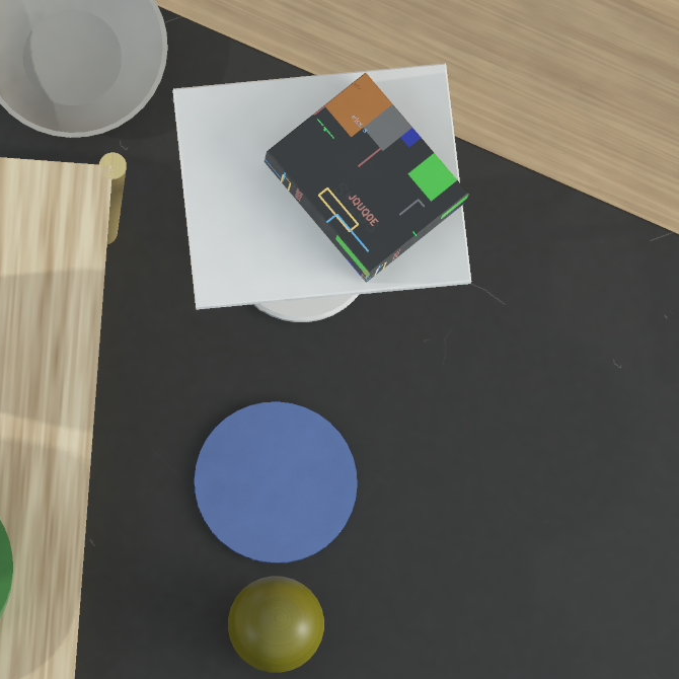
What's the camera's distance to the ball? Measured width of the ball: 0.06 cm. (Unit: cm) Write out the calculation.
0.06 cm can't be right, so I'll go by the picture.
True size: about 5.6 cm
Edges: (233, 603), (318, 645)
Size in pixels = sqrt((318 - 233)^2 + (645 - 603)^2) = 95 px
Focal length: about 4470 px
Distance = focal length * true size / size in pixels = 4470 * 5.6 / 95 = 263.5 cm
